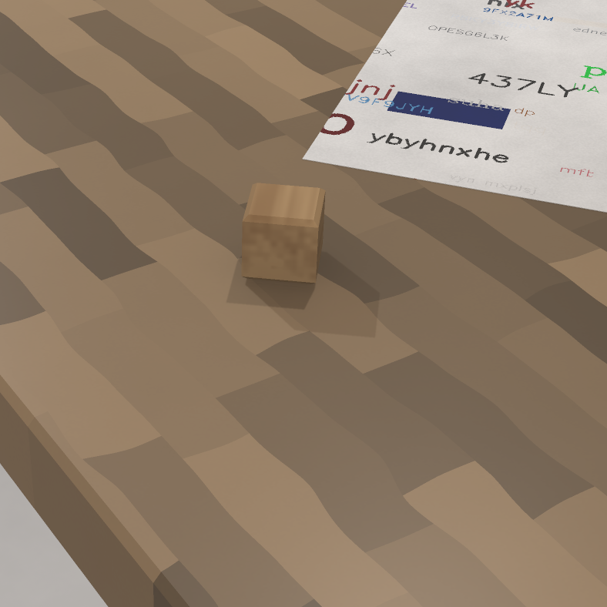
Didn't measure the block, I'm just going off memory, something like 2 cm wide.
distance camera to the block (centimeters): 37.3
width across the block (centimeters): 2.1
